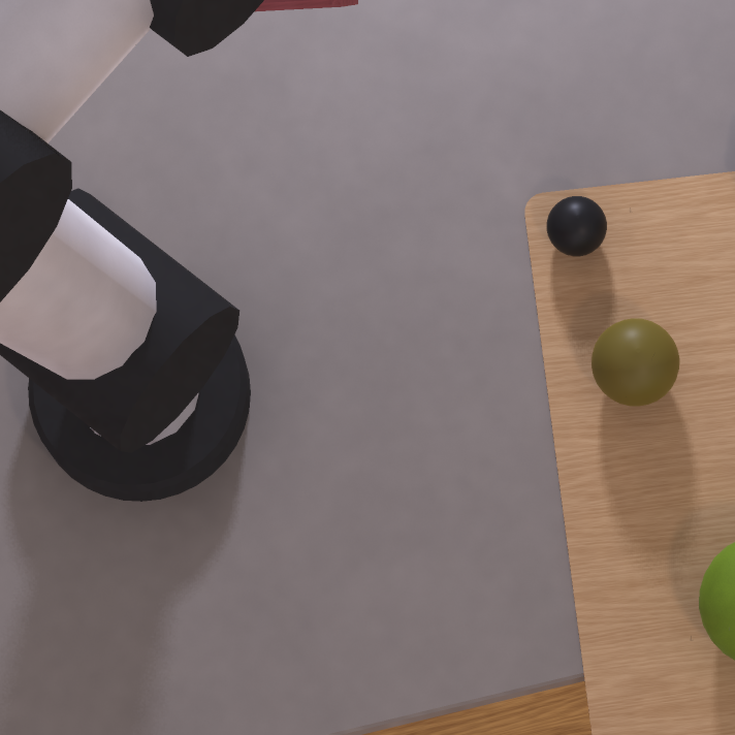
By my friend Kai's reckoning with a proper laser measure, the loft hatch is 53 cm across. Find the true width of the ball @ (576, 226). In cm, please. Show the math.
Depth ≈ 165.0 cm
Opposite edges: (547, 226), (606, 226)
Size in the image = 606 - 547 = 59 px
Focal length ≈ 2530 px
True size = depth * size in the image / focal length = 165.0 * 59 / 2530 = 3.8 cm
